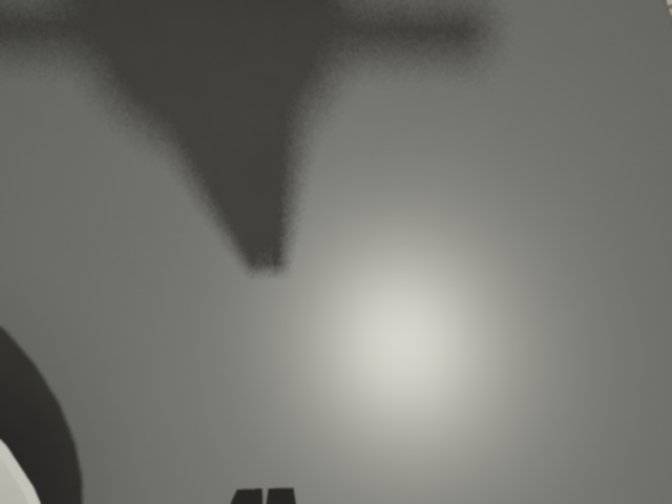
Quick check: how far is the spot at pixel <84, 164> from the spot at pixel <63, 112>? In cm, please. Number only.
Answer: 1.3
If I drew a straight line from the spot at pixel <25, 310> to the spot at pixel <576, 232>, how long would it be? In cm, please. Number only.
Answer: 14.7
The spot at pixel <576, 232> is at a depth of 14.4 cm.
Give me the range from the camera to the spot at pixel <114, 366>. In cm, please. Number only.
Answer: 15.7
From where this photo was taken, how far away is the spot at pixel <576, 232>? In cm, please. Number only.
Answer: 14.4
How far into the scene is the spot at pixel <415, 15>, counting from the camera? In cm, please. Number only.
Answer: 13.2
